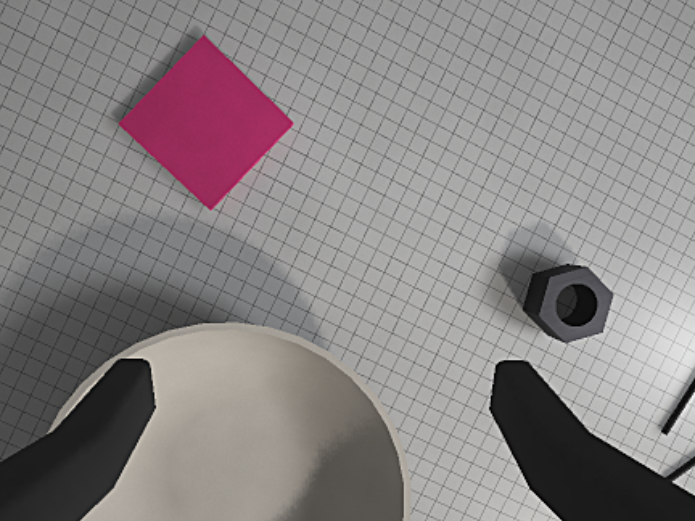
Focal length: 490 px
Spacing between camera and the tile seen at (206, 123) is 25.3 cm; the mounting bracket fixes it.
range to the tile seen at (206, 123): 25.3 cm.
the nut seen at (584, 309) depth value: 27.8 cm.
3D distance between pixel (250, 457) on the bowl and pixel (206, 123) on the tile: 18.2 cm.
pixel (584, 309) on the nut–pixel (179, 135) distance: 23.9 cm.
